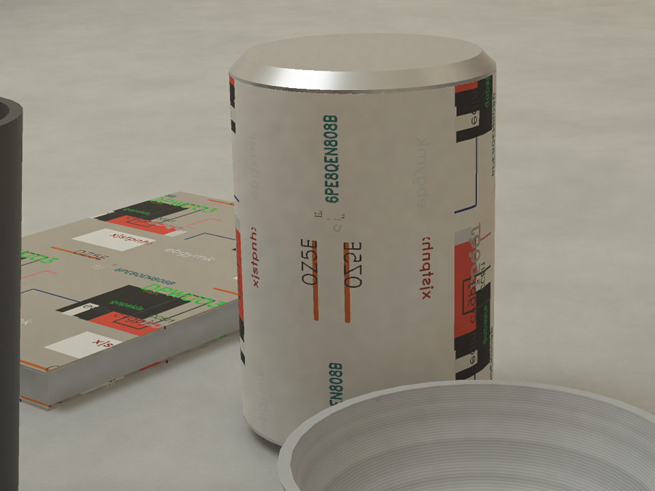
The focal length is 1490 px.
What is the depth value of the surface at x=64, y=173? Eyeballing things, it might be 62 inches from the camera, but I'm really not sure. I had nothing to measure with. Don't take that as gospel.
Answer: Its depth is about 29 inches.
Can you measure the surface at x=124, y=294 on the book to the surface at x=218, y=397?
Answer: Just about 3 inches.
